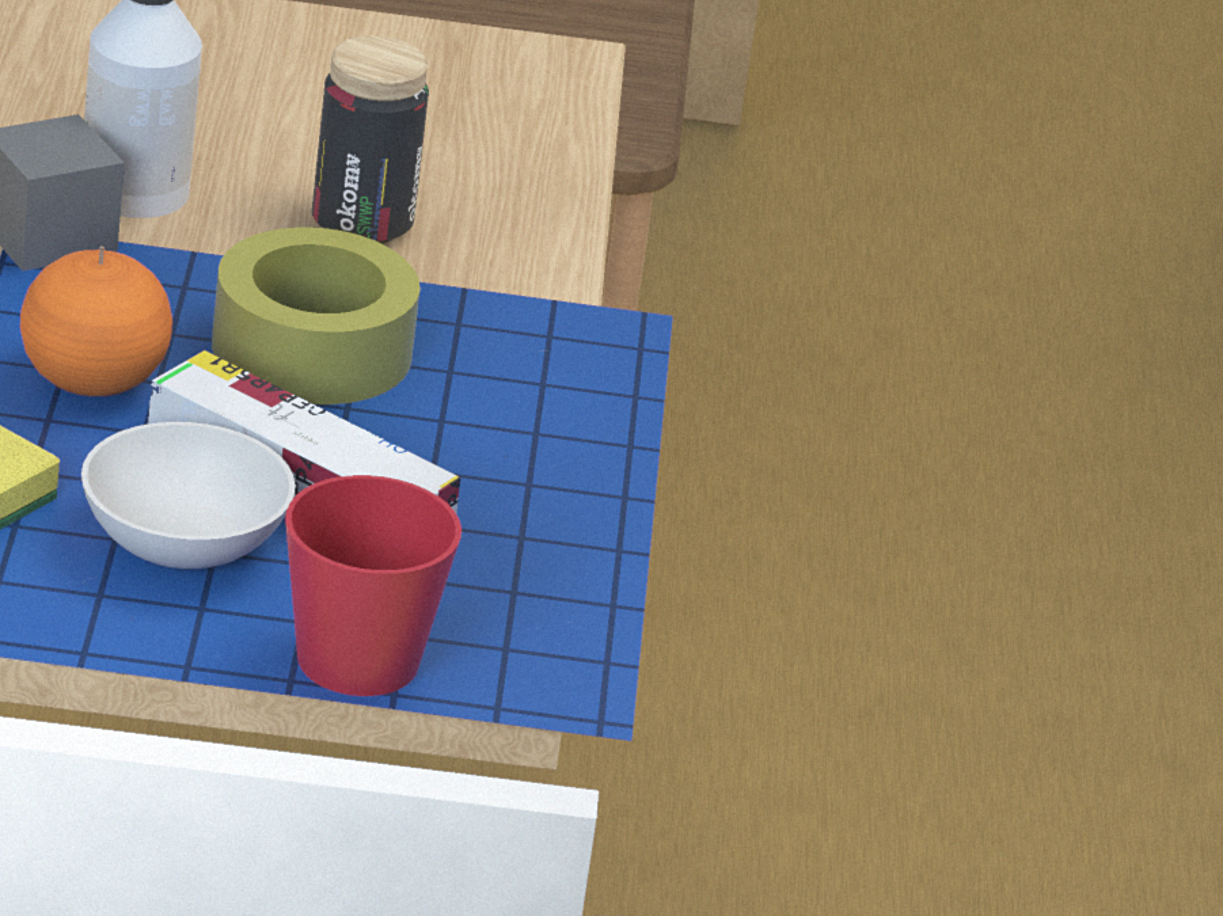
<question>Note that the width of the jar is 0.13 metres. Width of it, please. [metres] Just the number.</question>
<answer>0.13</answer>
